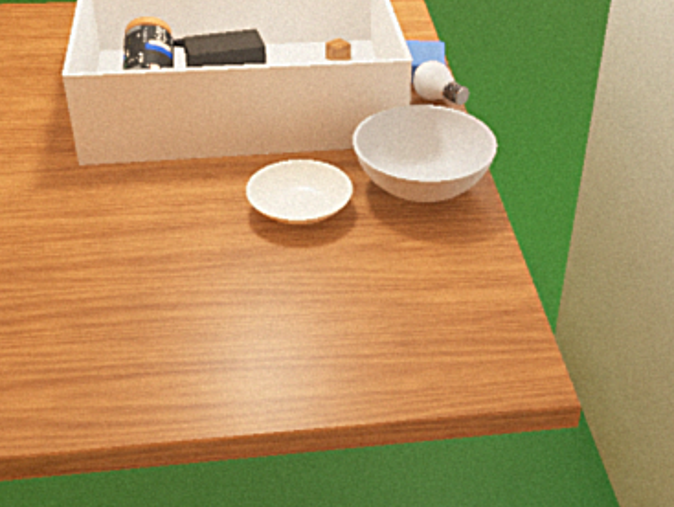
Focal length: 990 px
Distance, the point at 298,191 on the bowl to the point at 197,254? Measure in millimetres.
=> 153 mm
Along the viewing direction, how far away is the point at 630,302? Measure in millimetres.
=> 1675 mm
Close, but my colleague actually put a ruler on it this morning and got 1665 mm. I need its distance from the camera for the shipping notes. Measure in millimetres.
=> 1665 mm
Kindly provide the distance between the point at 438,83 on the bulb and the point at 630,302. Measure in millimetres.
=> 601 mm
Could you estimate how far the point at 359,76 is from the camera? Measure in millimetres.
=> 1180 mm
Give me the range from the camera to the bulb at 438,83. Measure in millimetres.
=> 1302 mm
